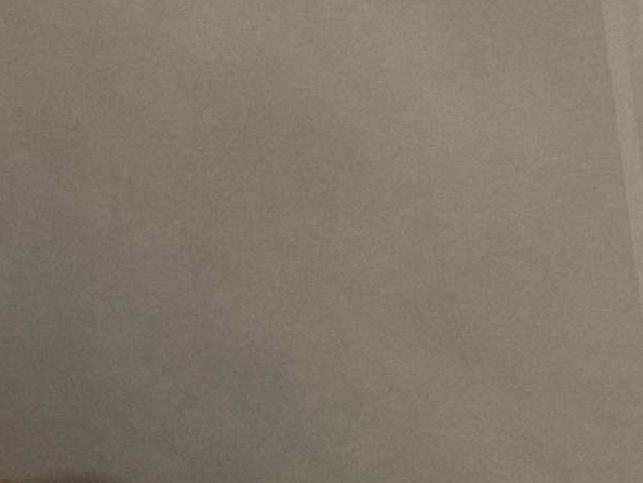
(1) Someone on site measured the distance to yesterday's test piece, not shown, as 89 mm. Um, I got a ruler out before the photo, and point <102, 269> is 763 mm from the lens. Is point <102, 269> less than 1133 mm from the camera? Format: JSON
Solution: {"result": true}
